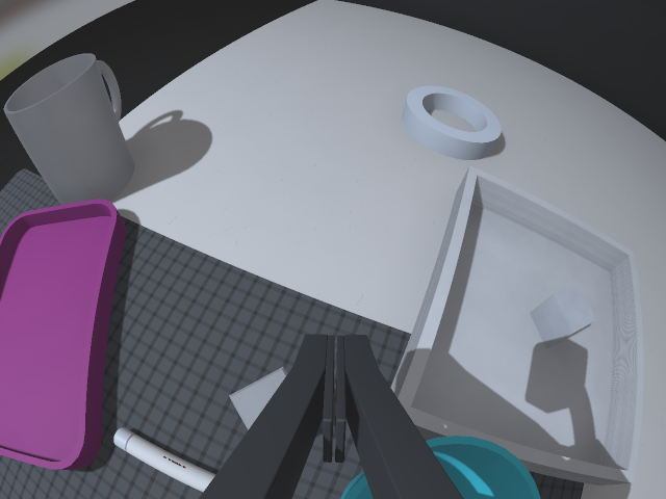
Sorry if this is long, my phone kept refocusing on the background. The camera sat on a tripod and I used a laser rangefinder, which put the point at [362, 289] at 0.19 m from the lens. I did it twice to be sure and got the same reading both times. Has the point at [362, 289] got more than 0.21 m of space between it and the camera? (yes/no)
no
